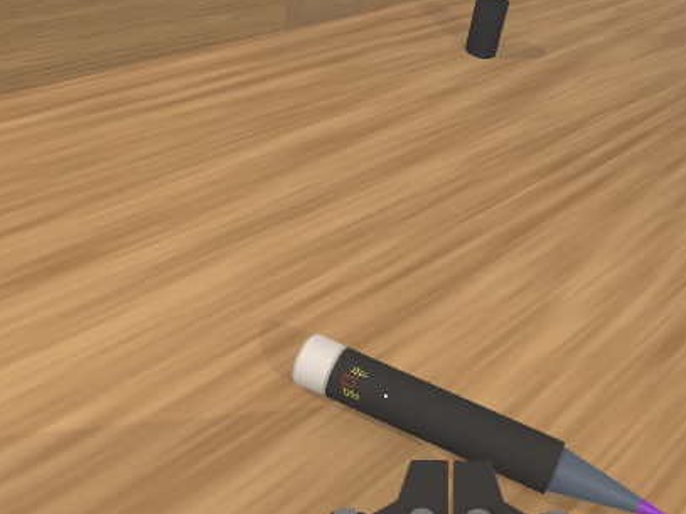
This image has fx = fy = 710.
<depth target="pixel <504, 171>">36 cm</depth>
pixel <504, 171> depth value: 36 cm
